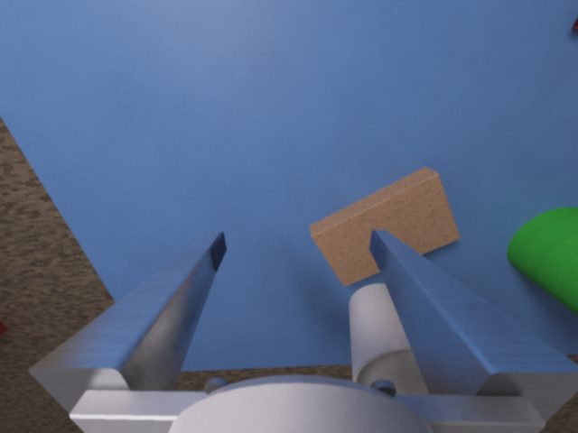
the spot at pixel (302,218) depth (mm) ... 220
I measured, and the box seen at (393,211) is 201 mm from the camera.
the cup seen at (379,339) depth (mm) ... 199
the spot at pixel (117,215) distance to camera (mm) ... 237
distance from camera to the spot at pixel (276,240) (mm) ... 245
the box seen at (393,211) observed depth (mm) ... 201
